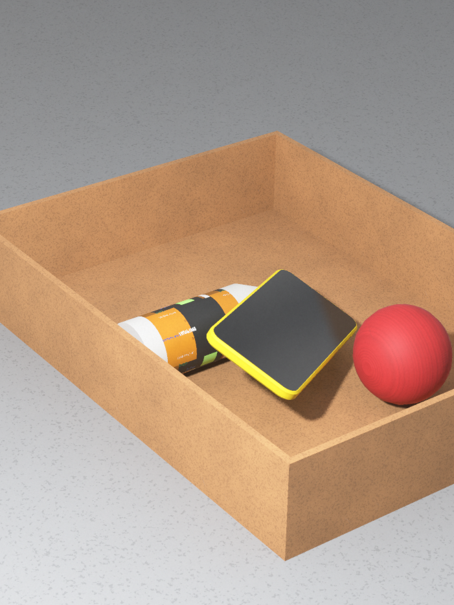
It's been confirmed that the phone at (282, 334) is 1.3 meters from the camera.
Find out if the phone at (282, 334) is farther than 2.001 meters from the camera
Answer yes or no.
No.
